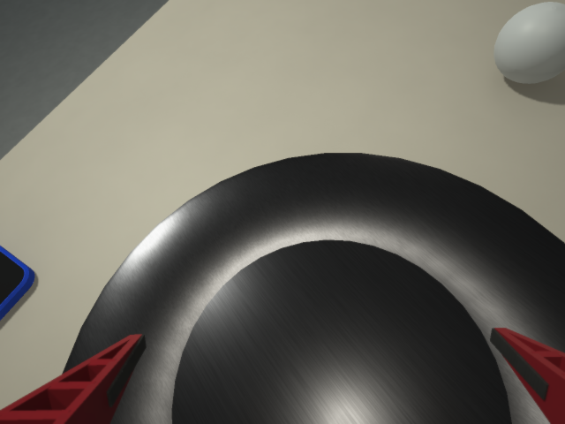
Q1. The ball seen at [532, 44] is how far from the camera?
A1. 0.218 meters or so.

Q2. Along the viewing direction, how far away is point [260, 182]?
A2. I'd say 0.227 meters.

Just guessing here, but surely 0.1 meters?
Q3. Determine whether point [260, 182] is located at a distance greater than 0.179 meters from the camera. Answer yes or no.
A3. yes

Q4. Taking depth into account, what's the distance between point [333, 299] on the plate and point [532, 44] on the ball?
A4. It comes to 0.197 meters.

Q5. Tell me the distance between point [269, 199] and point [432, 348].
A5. About 0.119 meters apart.

